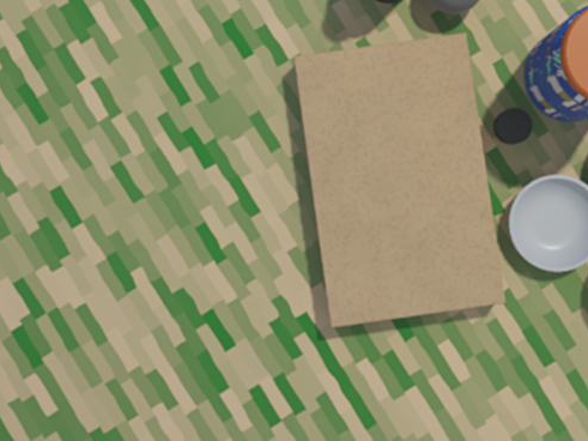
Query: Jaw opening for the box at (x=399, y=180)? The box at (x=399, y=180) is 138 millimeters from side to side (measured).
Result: 138 millimeters
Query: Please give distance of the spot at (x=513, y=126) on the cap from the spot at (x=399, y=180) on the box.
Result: 104 millimeters
